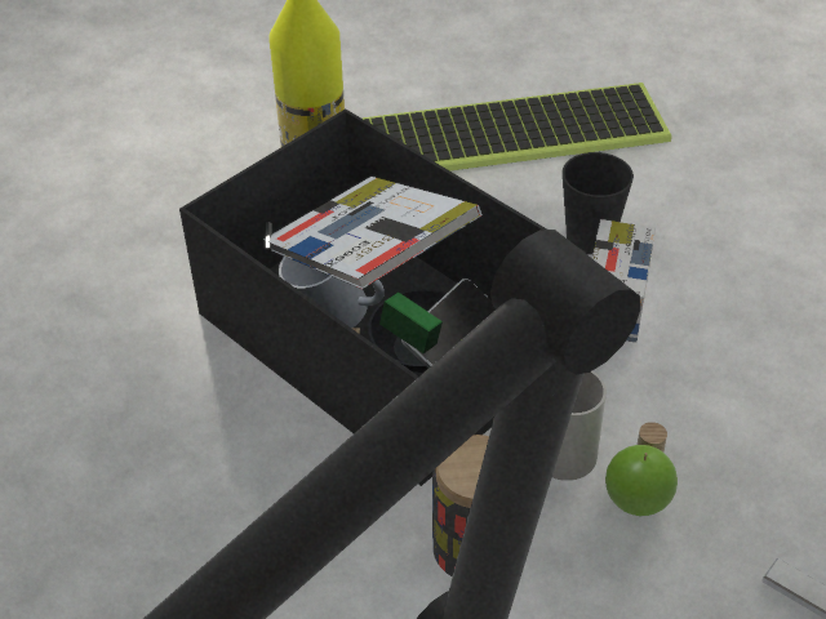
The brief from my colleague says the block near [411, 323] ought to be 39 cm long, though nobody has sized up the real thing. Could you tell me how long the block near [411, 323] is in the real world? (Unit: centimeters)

Roughly 7 cm

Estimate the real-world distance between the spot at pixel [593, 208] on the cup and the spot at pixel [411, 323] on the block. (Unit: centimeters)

Roughly 33 cm

